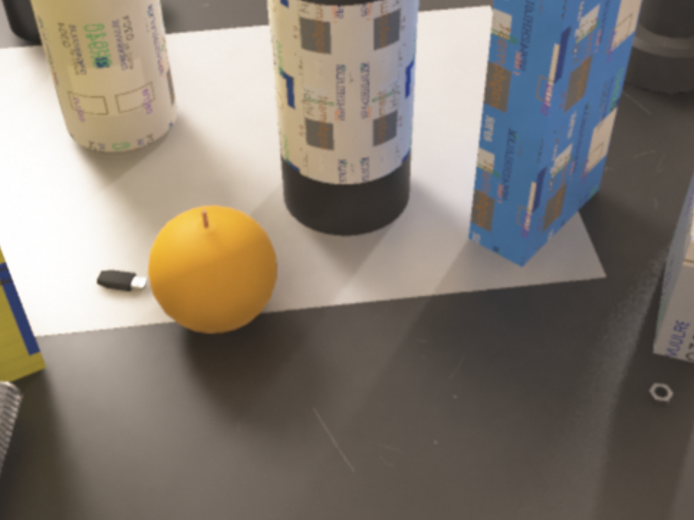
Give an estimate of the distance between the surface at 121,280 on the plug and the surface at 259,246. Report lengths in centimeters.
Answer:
9.4
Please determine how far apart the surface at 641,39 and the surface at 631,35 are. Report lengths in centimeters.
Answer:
13.9
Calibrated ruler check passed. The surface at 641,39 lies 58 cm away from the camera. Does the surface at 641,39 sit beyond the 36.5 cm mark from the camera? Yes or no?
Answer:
yes
